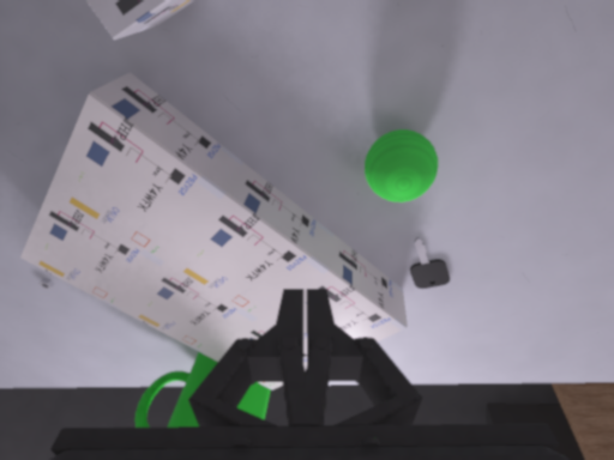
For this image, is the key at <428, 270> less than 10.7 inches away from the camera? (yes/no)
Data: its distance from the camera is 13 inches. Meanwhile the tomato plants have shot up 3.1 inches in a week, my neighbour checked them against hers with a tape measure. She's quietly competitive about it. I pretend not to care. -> no
